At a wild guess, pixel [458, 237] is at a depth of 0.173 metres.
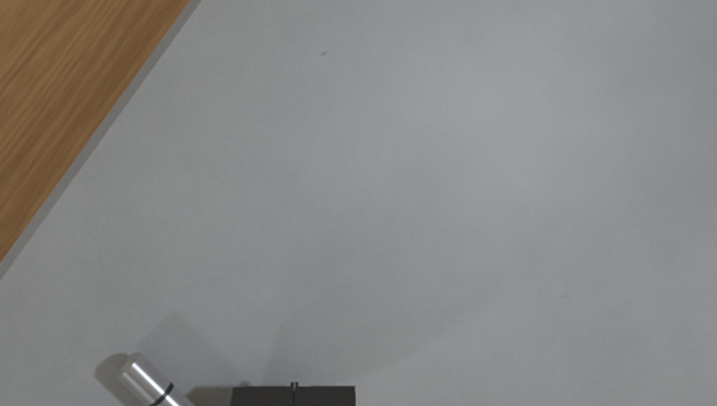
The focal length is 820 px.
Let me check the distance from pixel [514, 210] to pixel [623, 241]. About 0.031 metres.
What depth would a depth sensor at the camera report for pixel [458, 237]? About 0.185 metres.
